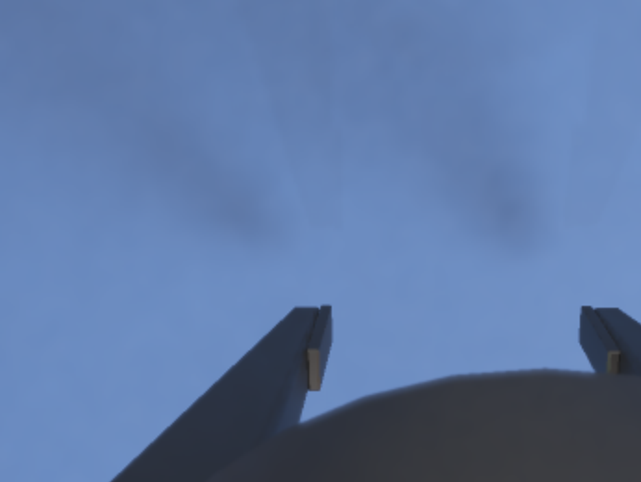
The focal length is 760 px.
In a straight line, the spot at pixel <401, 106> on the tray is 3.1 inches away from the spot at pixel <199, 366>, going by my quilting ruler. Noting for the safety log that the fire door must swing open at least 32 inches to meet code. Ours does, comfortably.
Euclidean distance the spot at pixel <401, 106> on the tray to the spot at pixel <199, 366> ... 3.1 inches.
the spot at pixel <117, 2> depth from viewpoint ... 6.7 inches.
